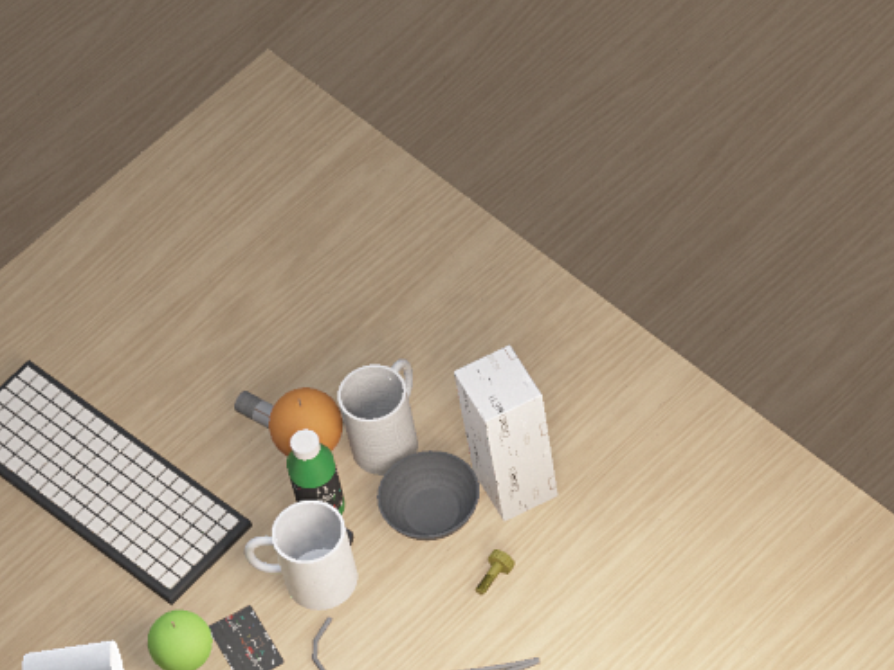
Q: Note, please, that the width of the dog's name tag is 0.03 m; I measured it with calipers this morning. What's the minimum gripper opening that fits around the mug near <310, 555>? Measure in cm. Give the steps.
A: Distance from the camera ≈ 350.6 cm
Edges: (276, 519), (349, 593)
Span in the image = √((349 − 276)² + (593 − 519)²) = 104 px
Focal length ≈ 3260 px
Real span = distance from the camera × span in the image / focal length = 350.6 × 104 / 3260 = 11.2 cm
